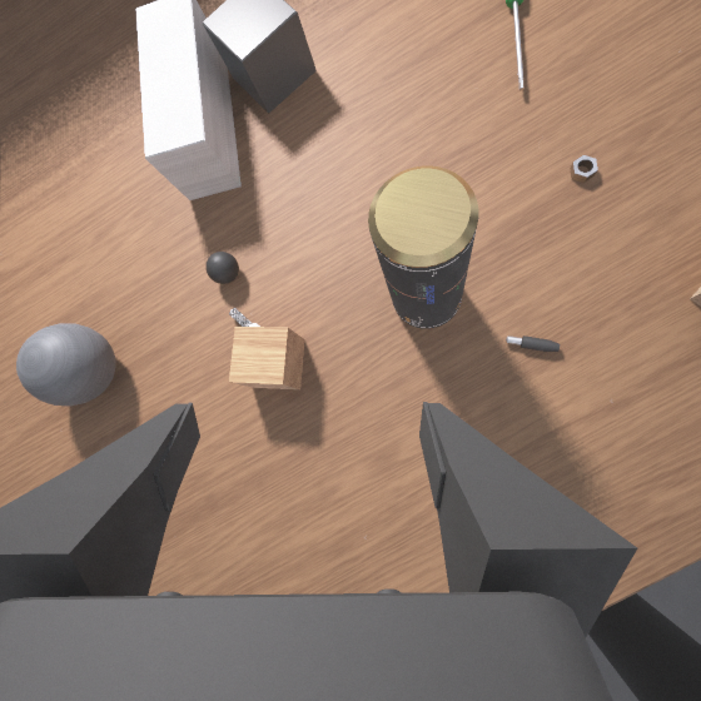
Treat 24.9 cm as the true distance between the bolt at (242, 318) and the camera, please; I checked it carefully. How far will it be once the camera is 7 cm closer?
That comes to 17.9 cm.
